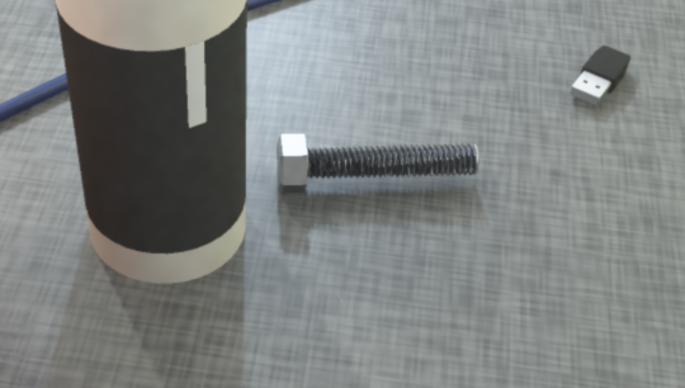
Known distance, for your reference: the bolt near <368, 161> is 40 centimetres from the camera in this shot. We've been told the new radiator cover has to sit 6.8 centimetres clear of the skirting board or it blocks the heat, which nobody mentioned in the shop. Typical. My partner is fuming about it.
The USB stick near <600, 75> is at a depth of 45.4 centimetres.
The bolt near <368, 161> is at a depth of 40 centimetres.
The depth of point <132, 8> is 29.1 centimetres.
